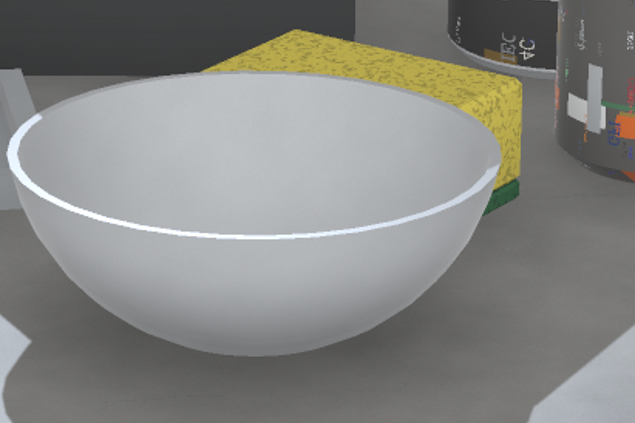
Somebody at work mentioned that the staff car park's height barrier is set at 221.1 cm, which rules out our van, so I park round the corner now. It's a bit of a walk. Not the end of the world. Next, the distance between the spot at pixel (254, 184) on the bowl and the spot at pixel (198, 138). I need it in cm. 2.2
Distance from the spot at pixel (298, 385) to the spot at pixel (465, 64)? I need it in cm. 29.1
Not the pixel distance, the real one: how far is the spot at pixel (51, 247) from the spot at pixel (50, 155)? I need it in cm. 5.7
